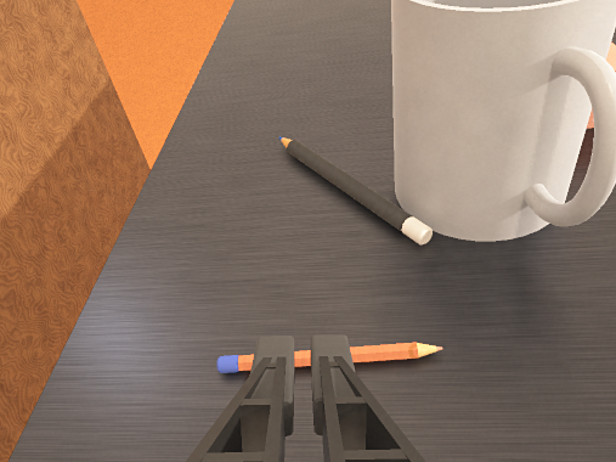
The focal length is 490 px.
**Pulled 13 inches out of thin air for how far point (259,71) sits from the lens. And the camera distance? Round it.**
17 inches.

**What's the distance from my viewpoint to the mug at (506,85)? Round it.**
7 inches.

